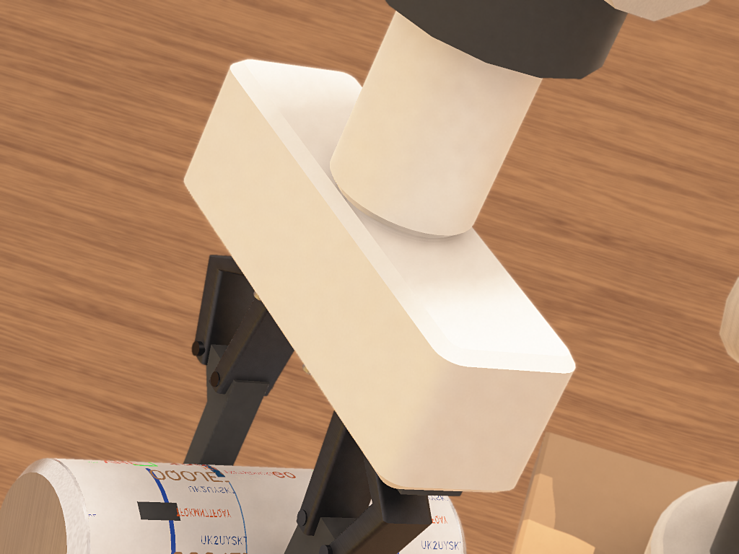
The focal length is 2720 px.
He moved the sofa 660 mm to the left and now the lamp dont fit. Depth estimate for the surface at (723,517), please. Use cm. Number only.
110

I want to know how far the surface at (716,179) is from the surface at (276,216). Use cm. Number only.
176.8

